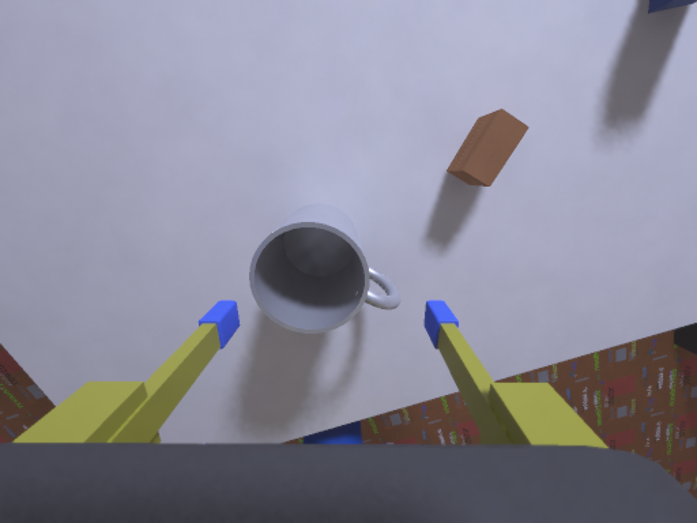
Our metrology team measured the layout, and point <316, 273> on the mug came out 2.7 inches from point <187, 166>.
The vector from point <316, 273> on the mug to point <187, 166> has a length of 2.7 inches.
